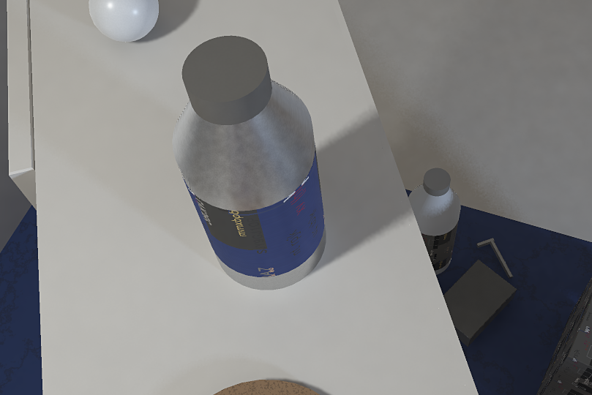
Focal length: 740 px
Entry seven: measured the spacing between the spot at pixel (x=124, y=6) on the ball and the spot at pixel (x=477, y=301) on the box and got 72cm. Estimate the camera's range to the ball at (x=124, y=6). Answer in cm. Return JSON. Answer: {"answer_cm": 45}
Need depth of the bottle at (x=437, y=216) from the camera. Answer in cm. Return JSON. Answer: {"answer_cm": 94.5}
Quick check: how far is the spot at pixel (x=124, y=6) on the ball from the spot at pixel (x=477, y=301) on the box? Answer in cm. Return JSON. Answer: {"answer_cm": 72}
